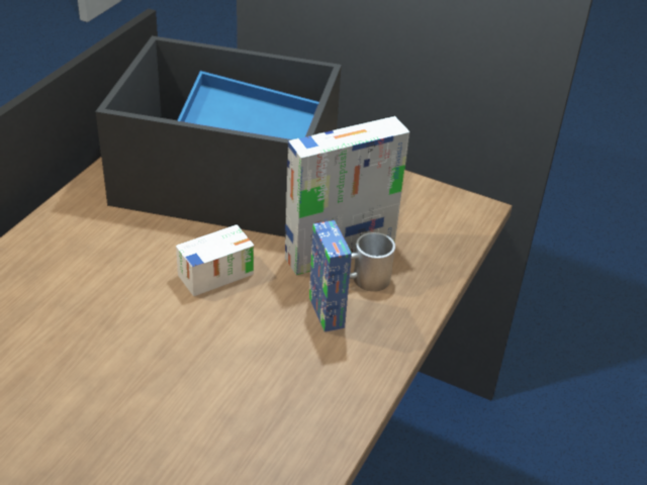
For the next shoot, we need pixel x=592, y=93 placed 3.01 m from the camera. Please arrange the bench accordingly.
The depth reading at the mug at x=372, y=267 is 1.7 m.
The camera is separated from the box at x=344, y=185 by 1.68 m.
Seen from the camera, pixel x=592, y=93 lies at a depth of 4.07 m.
